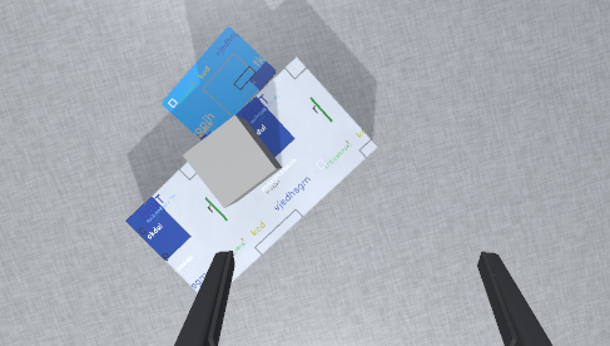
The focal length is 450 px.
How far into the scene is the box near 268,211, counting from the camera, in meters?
approximately 0.352 m
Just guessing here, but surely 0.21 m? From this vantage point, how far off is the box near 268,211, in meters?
approximately 0.352 m
